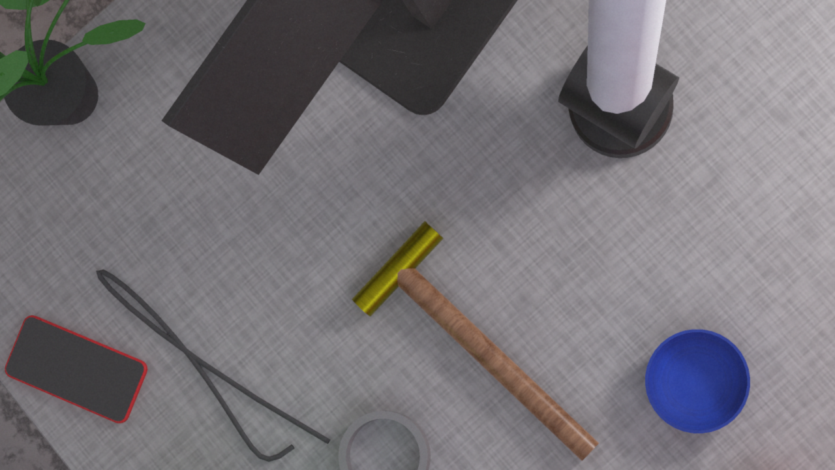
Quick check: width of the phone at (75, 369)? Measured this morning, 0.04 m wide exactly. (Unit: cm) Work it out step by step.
True size ~ 4.0 cm, as given
No estimate is needed, so the answer is 4.0 cm.
